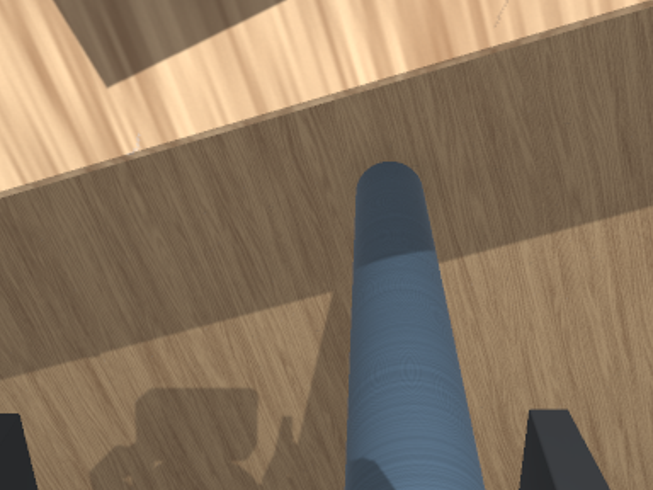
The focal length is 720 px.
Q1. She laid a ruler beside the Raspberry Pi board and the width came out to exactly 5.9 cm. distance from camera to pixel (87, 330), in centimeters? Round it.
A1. 108

